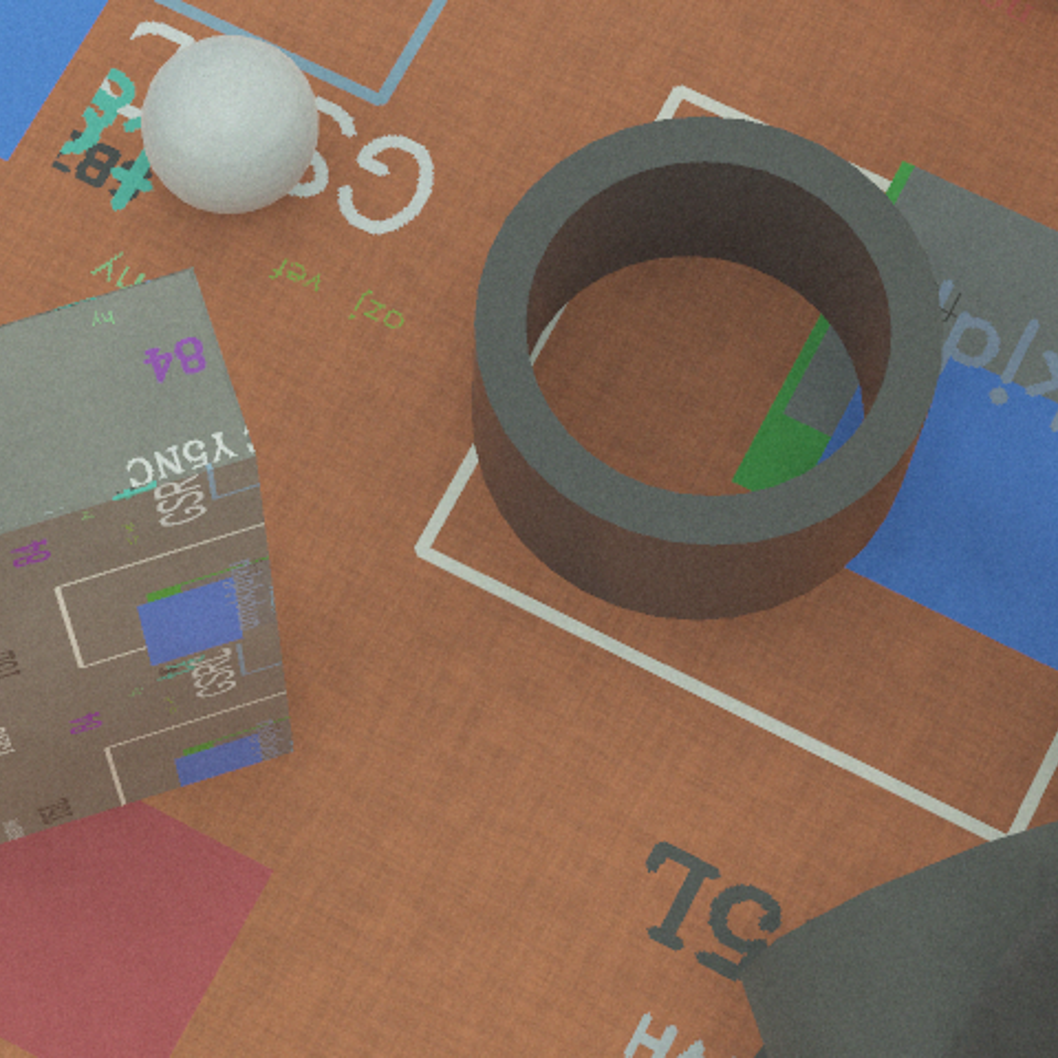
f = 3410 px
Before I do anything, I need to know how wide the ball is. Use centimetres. 3.9 cm
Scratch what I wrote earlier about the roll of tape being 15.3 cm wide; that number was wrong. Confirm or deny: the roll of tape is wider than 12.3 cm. no
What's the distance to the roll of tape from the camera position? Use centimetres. 74.7 cm
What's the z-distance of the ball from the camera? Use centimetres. 74.3 cm
